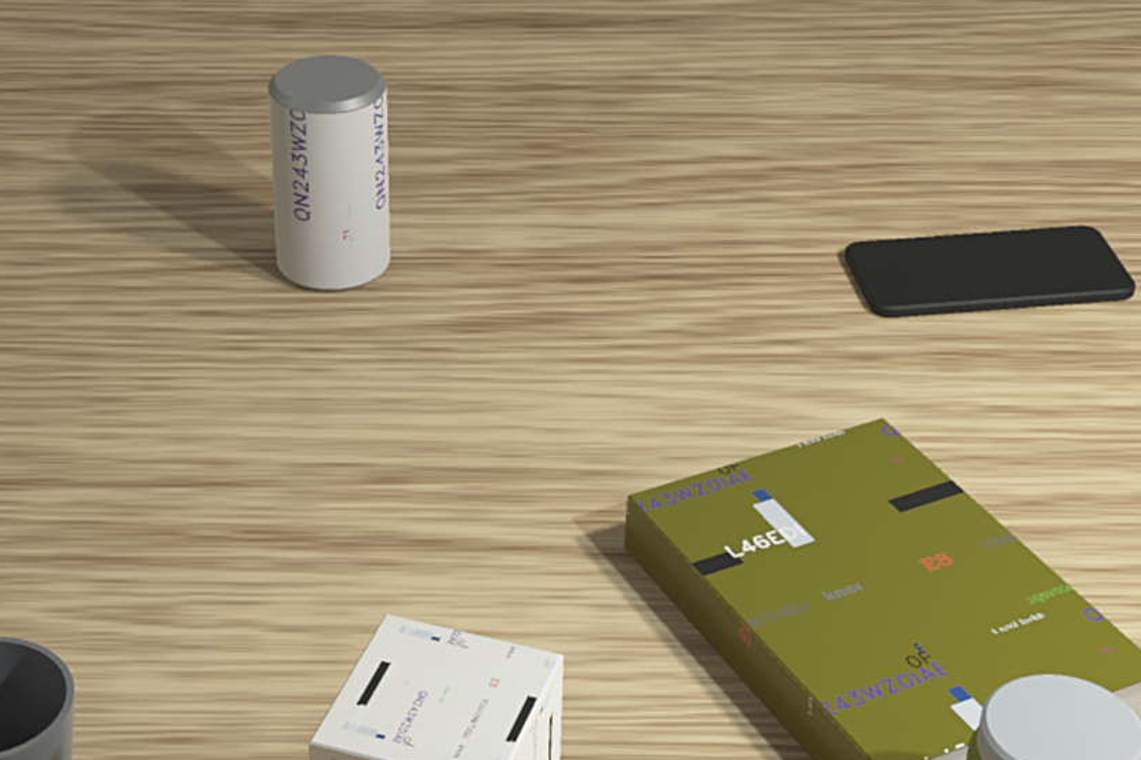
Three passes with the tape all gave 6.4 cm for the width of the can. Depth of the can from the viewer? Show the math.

Physical span = 6.4 cm, as given
Edge pixels: (273, 174), (388, 172)
Span in pixels = √((388 - 273)² + (174 - 172)²) = 115 px
Focal length ≈ 2390 px
Depth = focal length · physical span / span in pixels = 2390 · 6.4 / 115 = 133.0 cm
